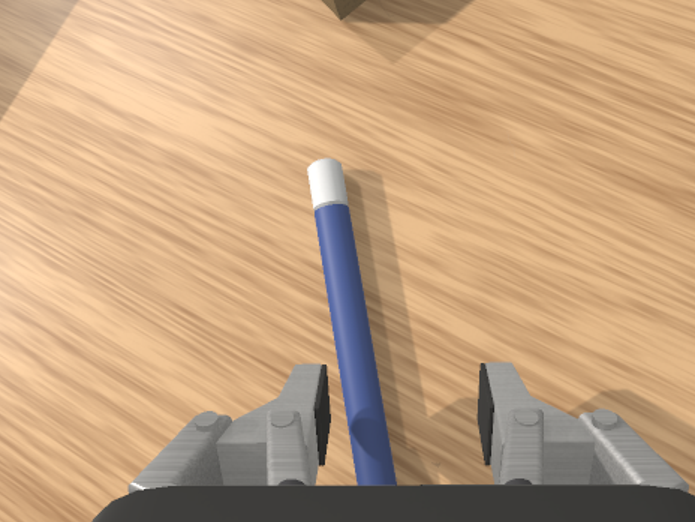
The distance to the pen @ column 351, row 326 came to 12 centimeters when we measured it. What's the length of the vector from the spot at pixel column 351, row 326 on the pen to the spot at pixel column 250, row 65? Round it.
7 centimeters
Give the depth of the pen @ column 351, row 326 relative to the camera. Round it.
12 centimeters
